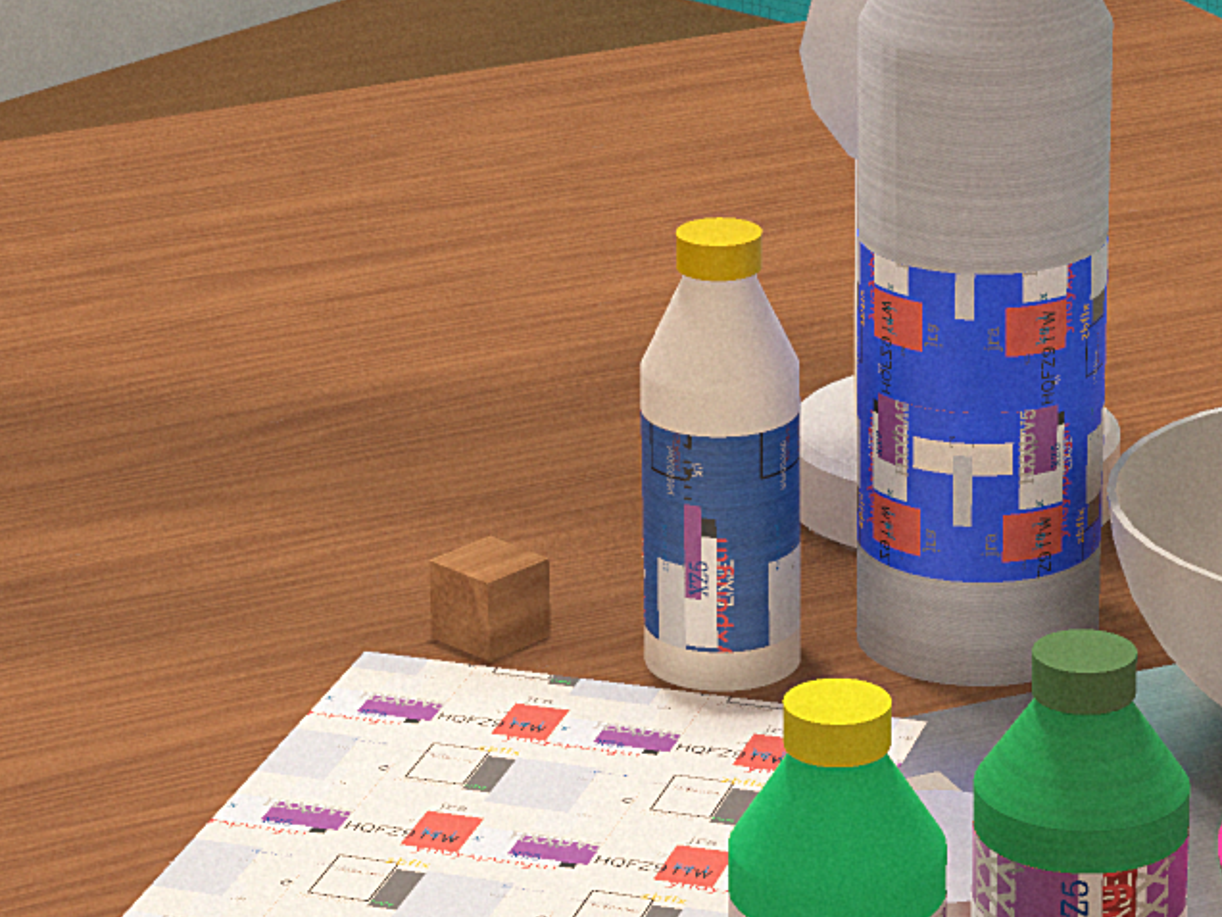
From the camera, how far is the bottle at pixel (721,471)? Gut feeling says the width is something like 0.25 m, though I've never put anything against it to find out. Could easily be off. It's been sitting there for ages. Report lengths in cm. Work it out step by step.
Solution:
Physical span ≈ 5.5 cm
Endpoints: (641, 455), (799, 453)
Apparent span = √((799 − 641)² + (455 − 453)²) = 158 px
Focal length ≈ 4430 px
Distance = focal length × physical span / apparent span = 4430 × 5.5 / 158 = 154.2 cm
